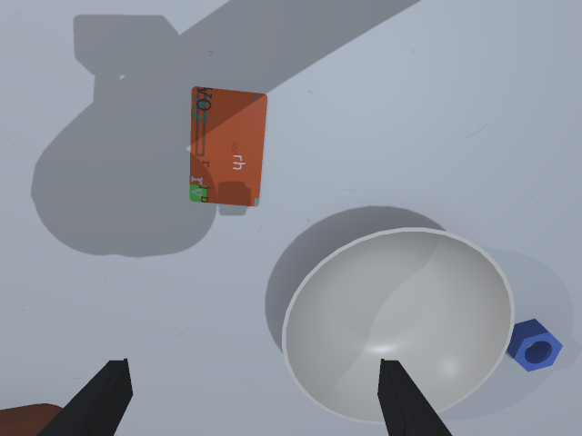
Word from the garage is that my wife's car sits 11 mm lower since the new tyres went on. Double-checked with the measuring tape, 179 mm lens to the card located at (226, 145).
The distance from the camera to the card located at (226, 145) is 179 mm.
